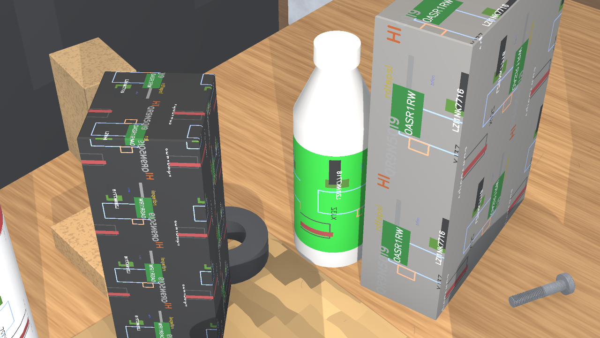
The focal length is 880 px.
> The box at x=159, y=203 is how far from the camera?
49.1 cm
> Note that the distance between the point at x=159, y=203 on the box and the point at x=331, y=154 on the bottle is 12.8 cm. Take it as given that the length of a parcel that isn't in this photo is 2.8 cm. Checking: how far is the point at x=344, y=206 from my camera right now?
57.7 cm
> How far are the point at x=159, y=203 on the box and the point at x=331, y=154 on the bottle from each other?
12.8 cm
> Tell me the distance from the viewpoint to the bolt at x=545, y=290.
57.9 cm
